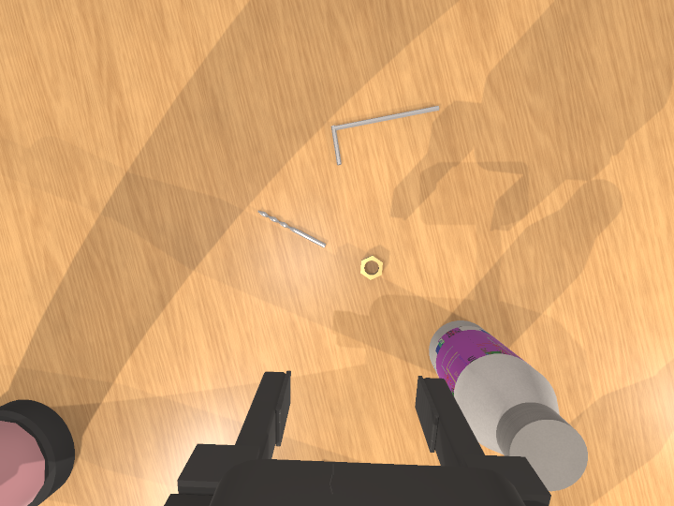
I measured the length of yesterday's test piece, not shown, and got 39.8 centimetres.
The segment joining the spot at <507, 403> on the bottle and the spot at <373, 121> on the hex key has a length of 19.7 centimetres.
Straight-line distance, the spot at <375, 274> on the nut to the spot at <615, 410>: 20.5 centimetres.
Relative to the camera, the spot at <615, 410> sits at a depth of 23 centimetres.
